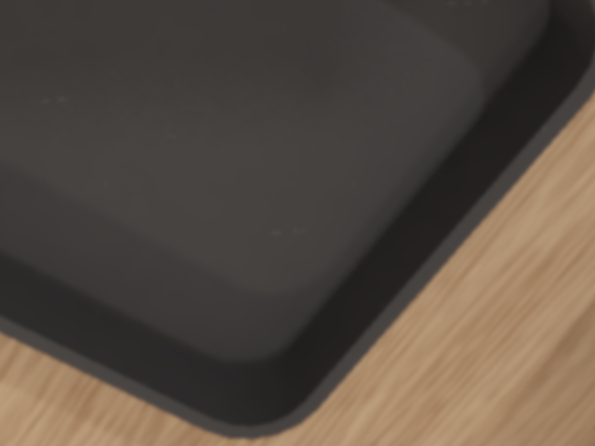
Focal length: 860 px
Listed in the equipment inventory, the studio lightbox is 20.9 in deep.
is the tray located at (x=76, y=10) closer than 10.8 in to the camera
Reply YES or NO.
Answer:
YES
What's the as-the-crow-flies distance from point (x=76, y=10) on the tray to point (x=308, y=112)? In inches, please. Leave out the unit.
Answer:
2.6
